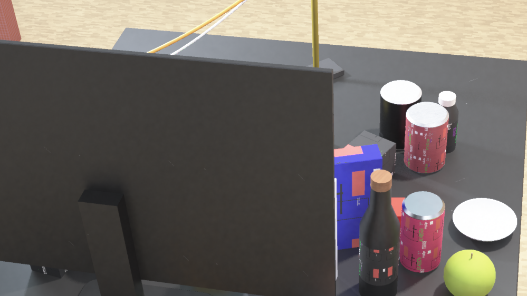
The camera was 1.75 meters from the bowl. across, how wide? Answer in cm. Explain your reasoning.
Depth ≈ 175.0 cm (given)
Edge pixels: (453, 219), (516, 219)
Size in the image = 516 − 453 = 63 px
Focal length ≈ 960 px
Real size = depth × size in the image / focal length = 175.0 × 63 / 960 = 11.5 cm
